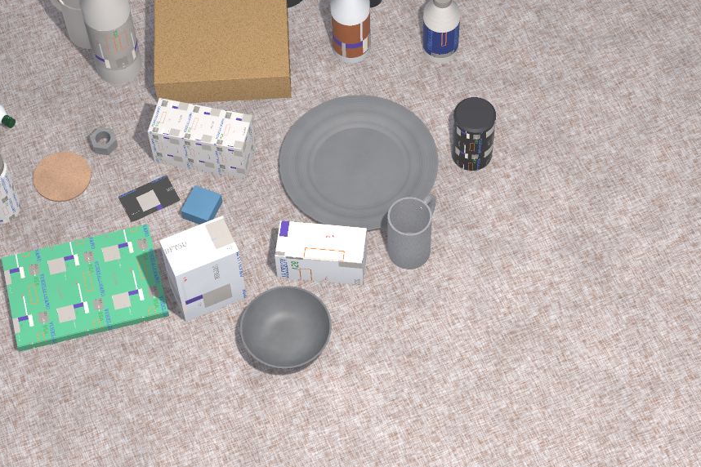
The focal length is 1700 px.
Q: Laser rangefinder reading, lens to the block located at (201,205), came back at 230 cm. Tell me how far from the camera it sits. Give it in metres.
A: 2.3 m
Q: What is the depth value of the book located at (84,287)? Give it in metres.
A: approximately 2.25 m
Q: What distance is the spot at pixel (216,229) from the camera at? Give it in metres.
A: approximately 2.15 m
